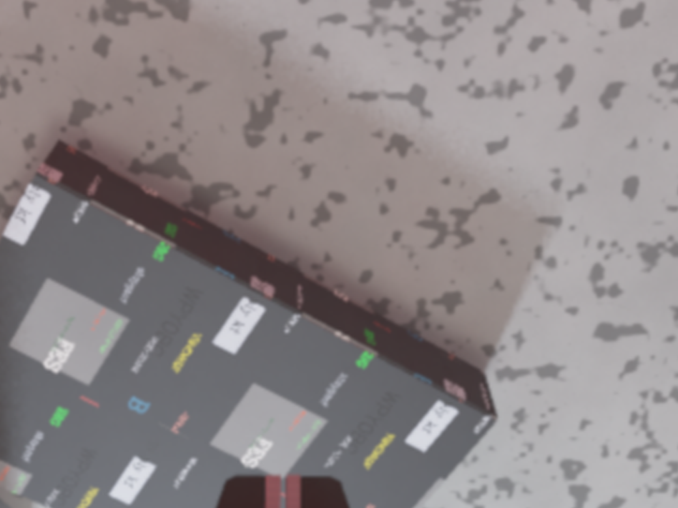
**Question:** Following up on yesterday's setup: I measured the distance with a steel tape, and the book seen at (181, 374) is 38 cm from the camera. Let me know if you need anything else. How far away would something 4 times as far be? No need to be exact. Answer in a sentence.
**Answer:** That comes to 152 cm.

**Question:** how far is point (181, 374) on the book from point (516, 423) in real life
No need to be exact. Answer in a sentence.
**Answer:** Taking depth into account, point (181, 374) on the book and point (516, 423) are 16 cm apart.

